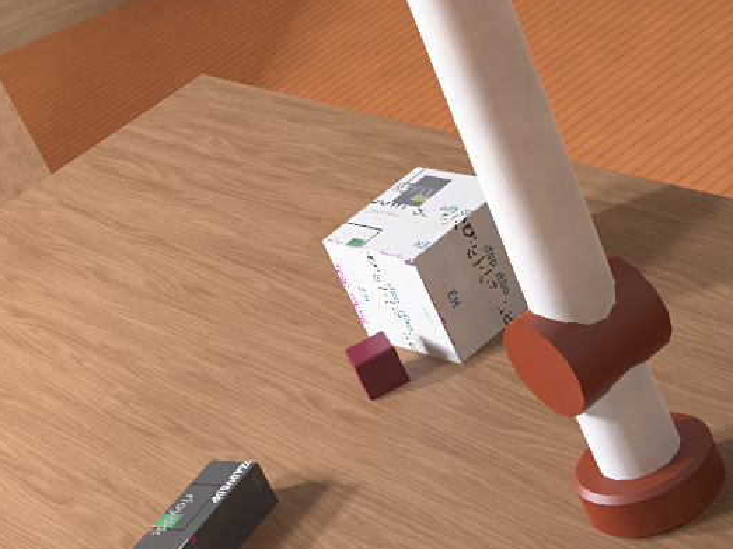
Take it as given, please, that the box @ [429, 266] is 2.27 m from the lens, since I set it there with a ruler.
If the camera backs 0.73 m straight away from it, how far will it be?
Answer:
3 m.
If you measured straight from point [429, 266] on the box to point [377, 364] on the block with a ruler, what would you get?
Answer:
0.12 m.
